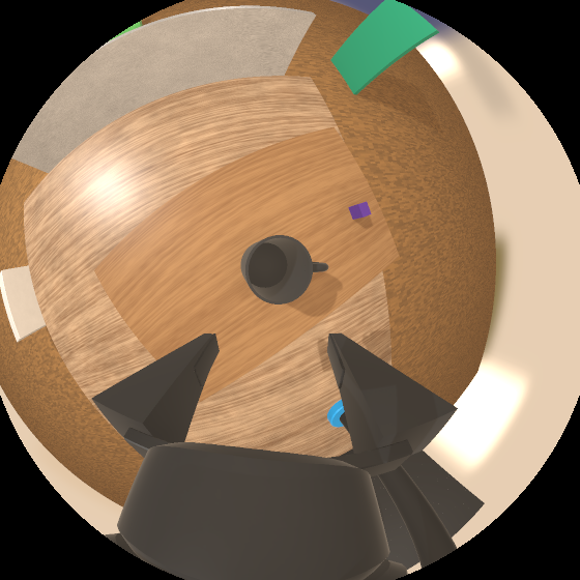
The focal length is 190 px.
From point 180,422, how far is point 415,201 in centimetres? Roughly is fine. 175
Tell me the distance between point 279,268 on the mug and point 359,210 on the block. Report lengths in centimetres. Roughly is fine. 16
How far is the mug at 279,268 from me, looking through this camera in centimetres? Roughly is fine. 28
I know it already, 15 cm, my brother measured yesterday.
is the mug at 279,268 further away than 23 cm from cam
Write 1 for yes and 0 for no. 0
